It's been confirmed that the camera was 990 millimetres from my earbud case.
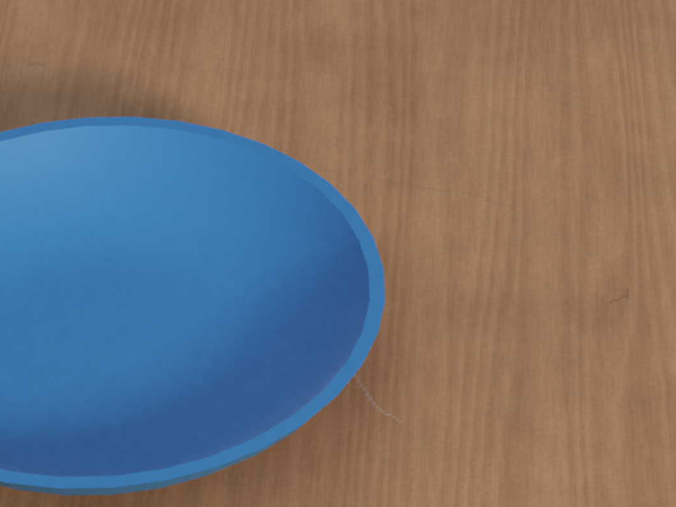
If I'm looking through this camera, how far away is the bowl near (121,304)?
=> 594 millimetres
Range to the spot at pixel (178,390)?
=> 574 millimetres
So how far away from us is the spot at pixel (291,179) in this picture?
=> 600 millimetres
